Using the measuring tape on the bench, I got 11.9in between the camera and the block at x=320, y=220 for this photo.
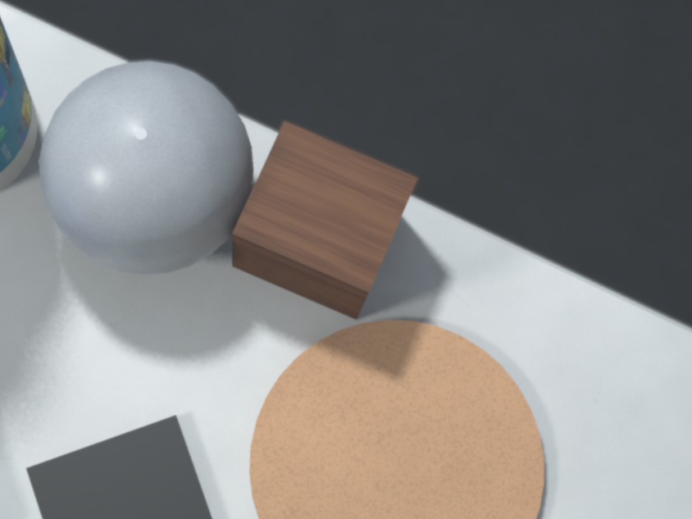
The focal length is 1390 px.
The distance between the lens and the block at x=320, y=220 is 11.9in.
